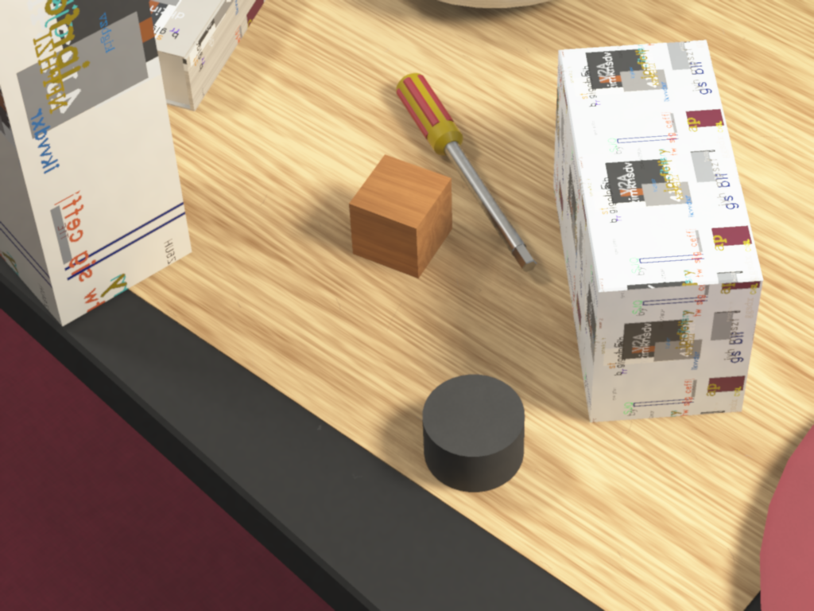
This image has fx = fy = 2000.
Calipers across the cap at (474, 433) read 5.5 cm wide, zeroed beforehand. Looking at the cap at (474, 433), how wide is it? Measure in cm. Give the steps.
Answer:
Real size ≈ 5.5 cm (given)
Answer: 5.5 cm
